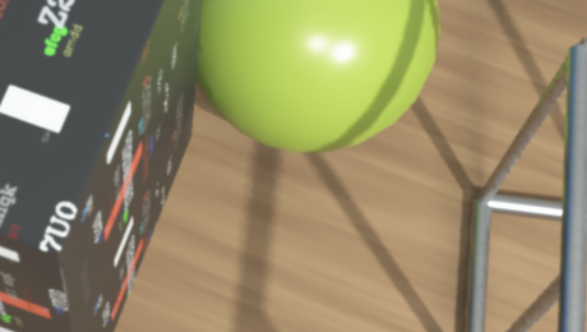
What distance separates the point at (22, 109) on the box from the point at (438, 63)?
22.2 centimeters.
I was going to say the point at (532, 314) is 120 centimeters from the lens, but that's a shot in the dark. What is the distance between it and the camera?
39.4 centimeters.
